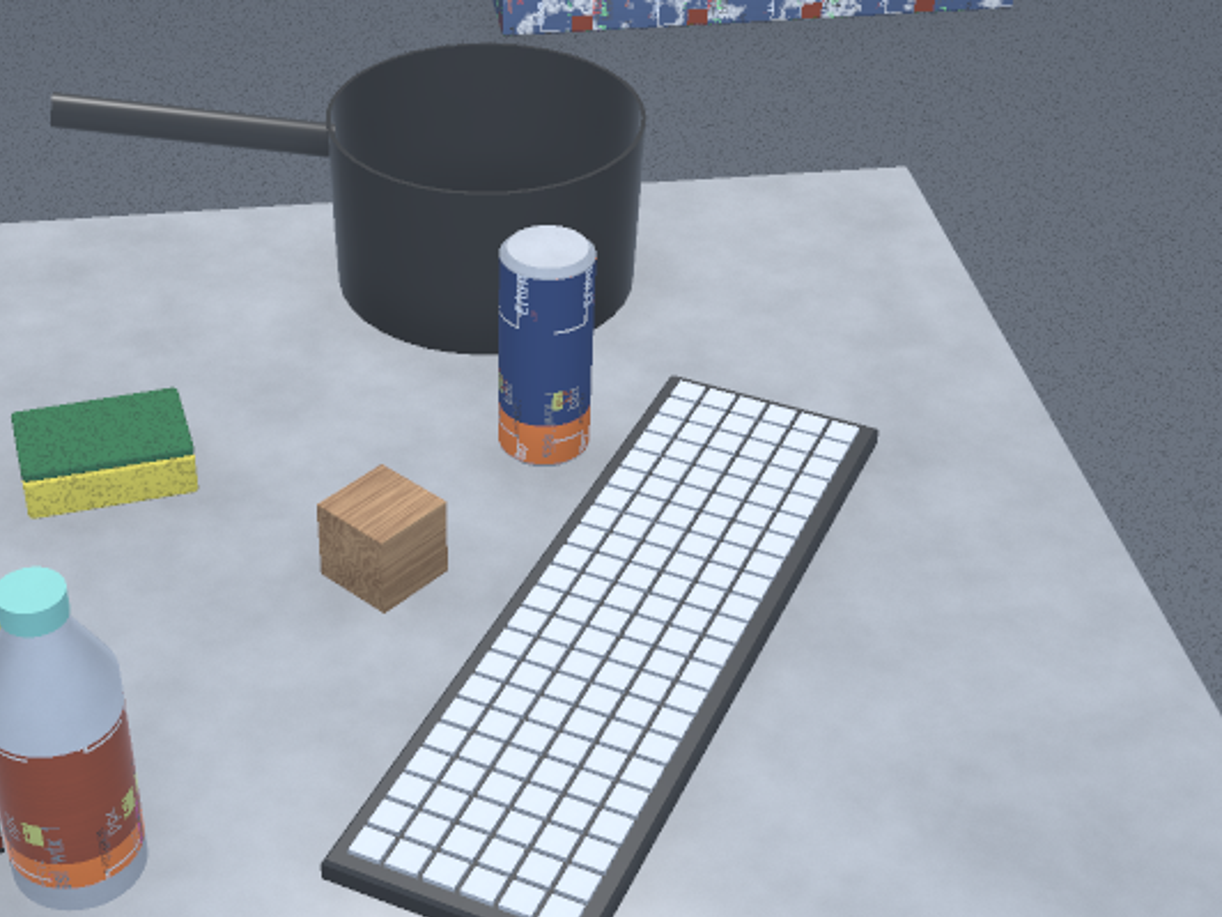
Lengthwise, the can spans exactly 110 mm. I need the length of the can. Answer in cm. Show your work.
Real size ≈ 11.0 cm (as stated)
No estimate is needed, so the answer is 11.0 cm.
